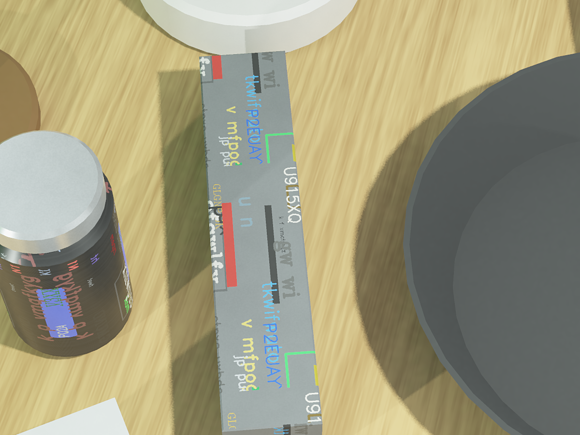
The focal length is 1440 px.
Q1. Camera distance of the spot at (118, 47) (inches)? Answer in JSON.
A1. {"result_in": 31.2}

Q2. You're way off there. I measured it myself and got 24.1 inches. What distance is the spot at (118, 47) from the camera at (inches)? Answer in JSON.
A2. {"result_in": 24.1}

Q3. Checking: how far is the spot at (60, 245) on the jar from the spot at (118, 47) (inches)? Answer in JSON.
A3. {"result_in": 6.5}

